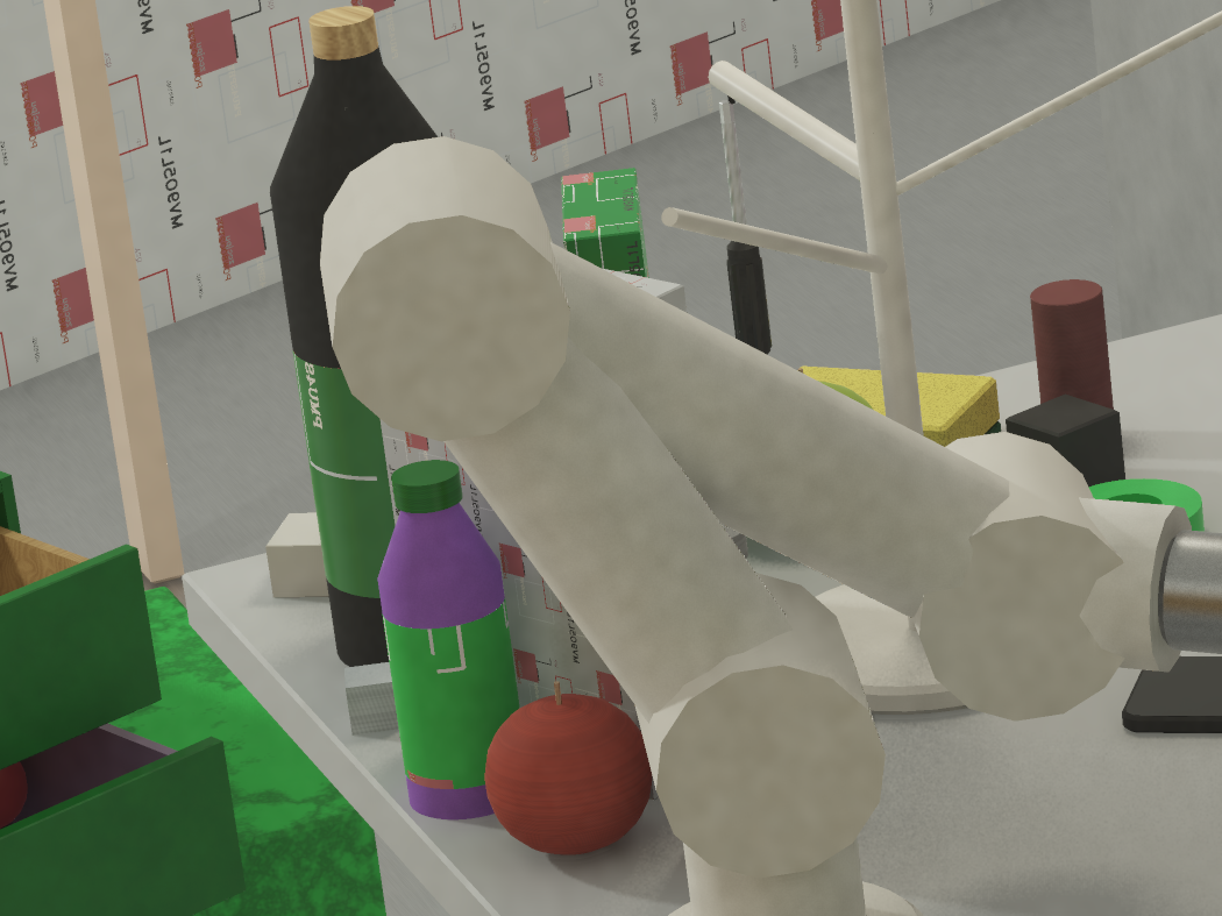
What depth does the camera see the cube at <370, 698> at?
Approximately 2.77 m
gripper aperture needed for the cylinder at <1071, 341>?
Approximately 0.03 m
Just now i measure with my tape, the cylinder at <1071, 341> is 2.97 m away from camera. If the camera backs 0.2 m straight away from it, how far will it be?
3.17 m
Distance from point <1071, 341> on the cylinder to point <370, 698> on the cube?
Approximately 0.43 m
